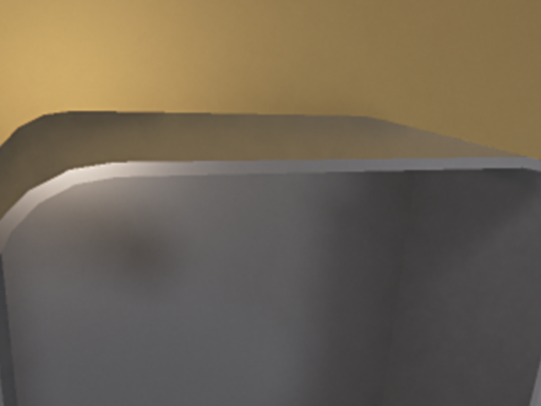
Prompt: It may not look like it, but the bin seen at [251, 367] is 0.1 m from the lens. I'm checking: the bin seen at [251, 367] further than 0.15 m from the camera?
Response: no

